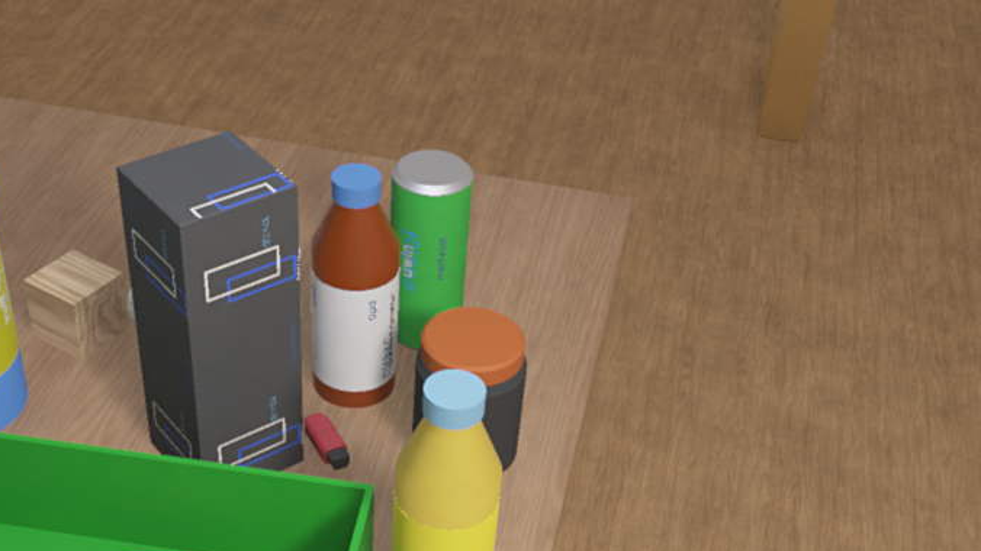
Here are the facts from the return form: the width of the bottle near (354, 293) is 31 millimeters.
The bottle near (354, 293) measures 31 millimeters across.
